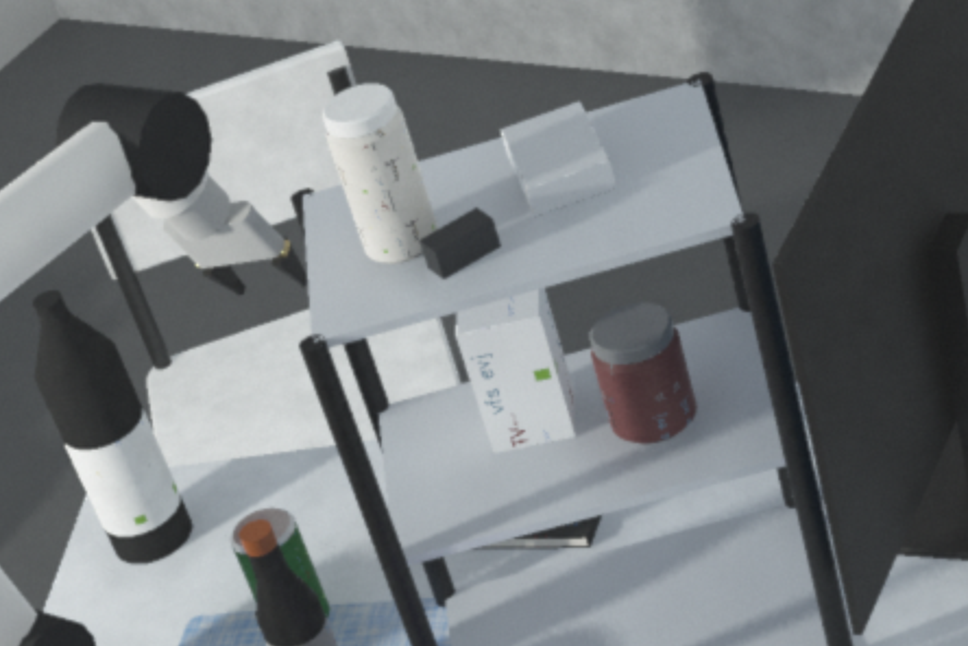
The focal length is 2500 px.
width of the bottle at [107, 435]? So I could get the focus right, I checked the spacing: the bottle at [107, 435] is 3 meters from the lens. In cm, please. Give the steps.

Distance = 300.0 cm (your figure)
Endpoints: (64, 442), (142, 408)
Apparent size = sqrt((142 - 64)^2 + (442 - 408)^2) = 85 px
Actual size = distance * apparent size / focal length = 300.0 * 85 / 2500 = 10.2 cm
